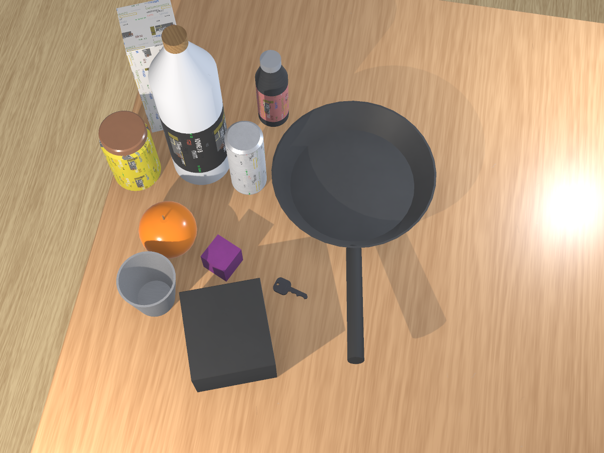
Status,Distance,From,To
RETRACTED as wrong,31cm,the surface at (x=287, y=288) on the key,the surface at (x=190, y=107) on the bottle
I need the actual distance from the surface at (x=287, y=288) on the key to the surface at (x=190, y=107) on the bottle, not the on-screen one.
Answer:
29.8cm
